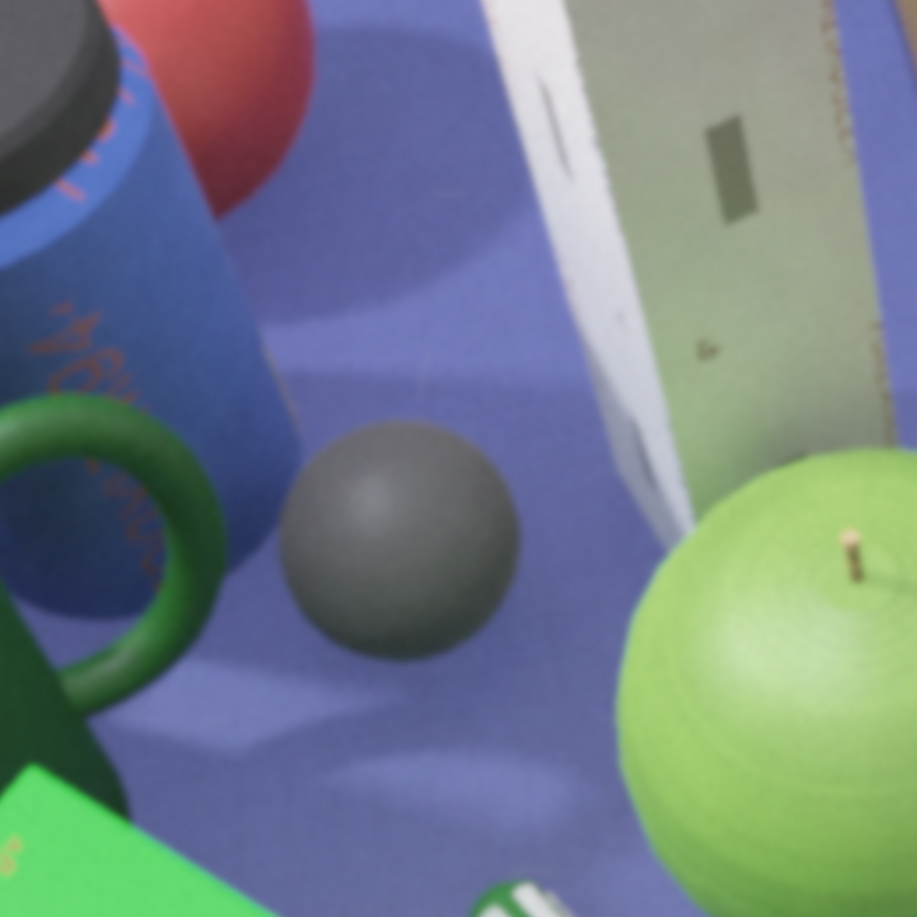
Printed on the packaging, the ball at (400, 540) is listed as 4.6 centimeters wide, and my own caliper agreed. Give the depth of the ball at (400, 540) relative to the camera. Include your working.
Real size = 4.6 cm, as given
Edges: (281, 540), (519, 540)
Apparent size = 519 - 281 = 238 px
Focal length: about 2620 px
Distance from the camera = focal length * real size / apparent size = 2620 * 4.6 / 238 = 50.6 cm
